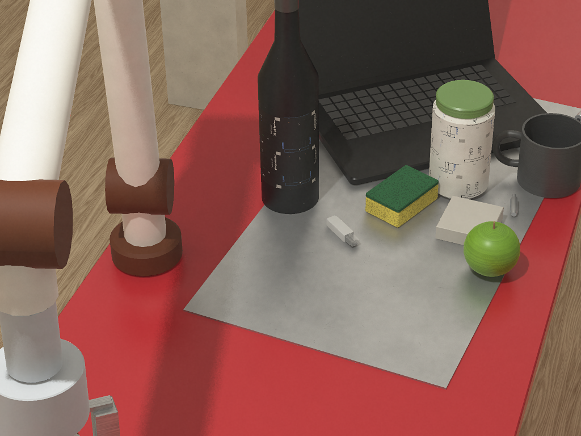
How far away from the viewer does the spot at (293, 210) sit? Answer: 178 cm
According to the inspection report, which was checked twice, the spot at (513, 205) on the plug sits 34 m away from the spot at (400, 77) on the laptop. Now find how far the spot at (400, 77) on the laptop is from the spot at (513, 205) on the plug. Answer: It looks closer to 34 cm, so I'd double-check that 34 m.
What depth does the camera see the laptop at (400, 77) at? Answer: 203 cm
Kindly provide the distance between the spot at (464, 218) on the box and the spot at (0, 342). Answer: 146 cm
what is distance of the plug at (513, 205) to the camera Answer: 178 cm
